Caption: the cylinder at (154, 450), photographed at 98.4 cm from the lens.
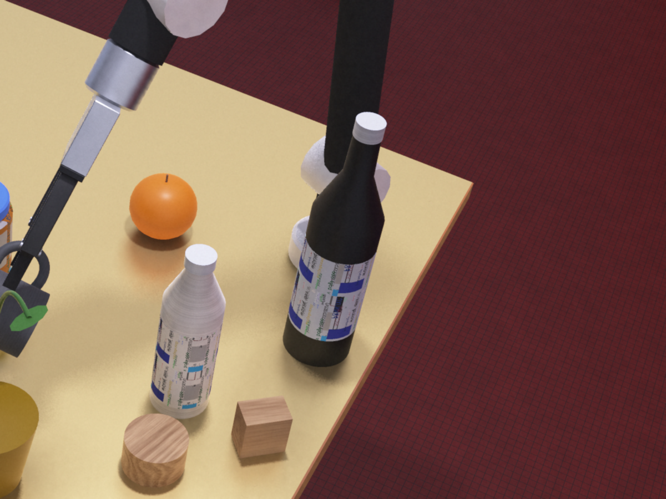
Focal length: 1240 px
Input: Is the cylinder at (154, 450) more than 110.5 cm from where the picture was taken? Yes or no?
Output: No
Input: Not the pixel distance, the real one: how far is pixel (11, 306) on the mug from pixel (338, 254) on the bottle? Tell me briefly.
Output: Straight line: 27.2 cm.
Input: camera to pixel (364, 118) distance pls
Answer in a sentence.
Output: The camera is 99.8 cm from pixel (364, 118).
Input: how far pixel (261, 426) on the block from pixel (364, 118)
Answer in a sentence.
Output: It comes to 26.4 cm.
